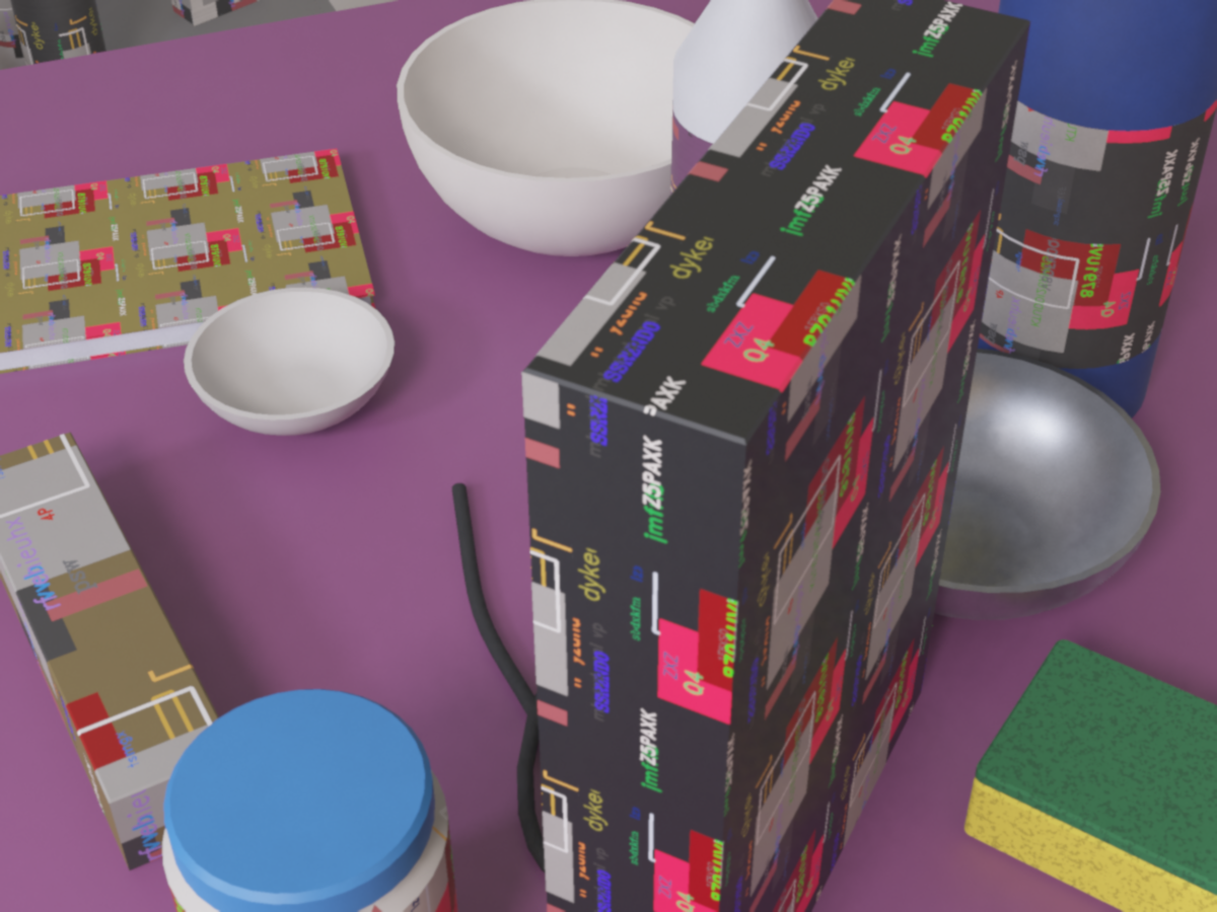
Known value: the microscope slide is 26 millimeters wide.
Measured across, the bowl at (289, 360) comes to 87 millimeters.
